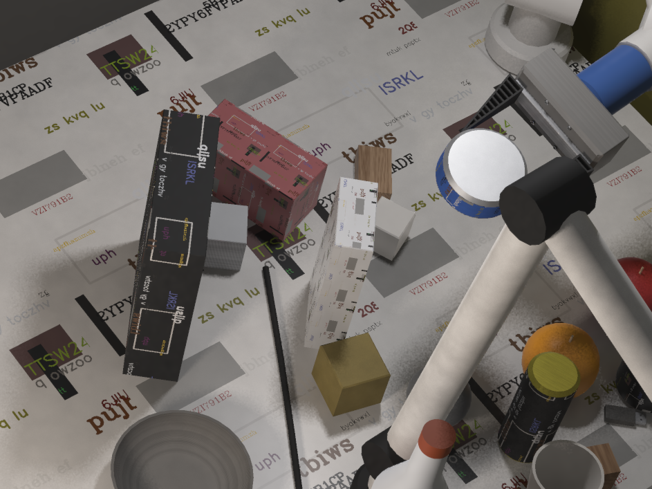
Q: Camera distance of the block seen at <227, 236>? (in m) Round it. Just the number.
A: 2.3
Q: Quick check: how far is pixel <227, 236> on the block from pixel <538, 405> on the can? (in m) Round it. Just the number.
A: 0.4
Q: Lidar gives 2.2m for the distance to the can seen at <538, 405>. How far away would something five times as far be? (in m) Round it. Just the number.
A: 11
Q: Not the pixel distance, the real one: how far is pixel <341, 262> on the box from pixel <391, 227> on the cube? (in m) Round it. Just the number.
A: 0.2
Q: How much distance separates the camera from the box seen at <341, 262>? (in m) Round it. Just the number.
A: 2.2
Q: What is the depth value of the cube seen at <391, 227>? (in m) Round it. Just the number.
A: 2.4
